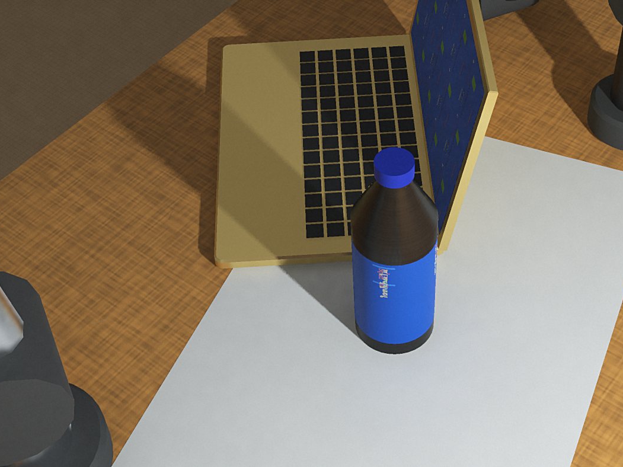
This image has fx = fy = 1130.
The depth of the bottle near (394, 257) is 85 centimetres.
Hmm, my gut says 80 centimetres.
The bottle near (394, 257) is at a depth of 85 centimetres.
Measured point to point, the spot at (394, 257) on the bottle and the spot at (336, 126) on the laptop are 29 centimetres apart.
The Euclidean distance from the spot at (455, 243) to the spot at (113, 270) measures 31 centimetres.
